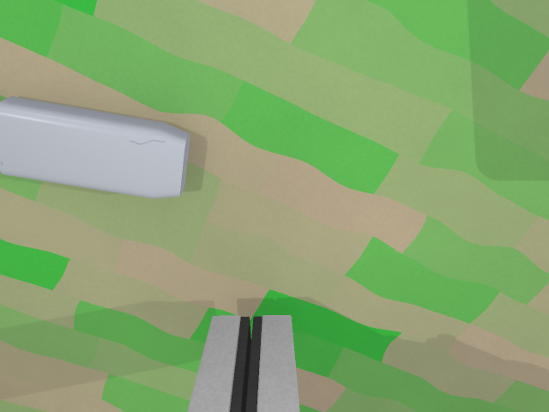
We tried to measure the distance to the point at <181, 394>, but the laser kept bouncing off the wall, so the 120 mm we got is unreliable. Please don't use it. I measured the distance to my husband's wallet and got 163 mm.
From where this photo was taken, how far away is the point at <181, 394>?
About 150 mm.
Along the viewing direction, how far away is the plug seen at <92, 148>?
Approximately 105 mm.
